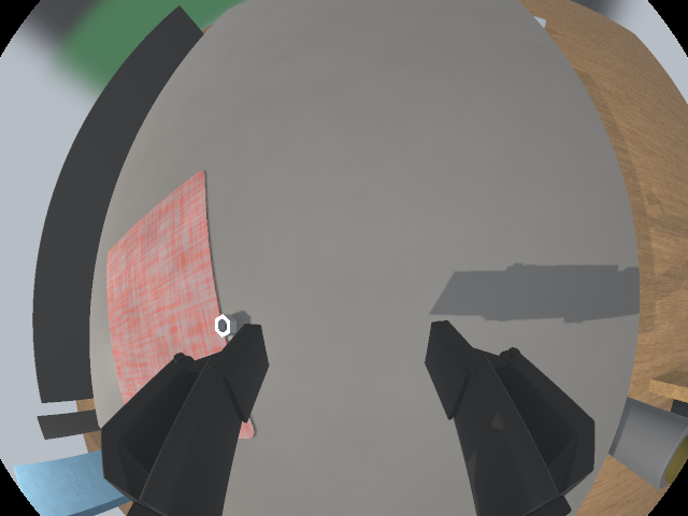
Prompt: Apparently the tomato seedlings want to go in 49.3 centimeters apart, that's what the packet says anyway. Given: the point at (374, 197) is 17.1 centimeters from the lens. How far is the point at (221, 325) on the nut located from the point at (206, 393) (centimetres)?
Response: Around 13.8 cm.

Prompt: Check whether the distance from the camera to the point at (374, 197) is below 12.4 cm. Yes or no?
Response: No.

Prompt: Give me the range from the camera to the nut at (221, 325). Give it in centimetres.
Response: Around 17.8 cm.

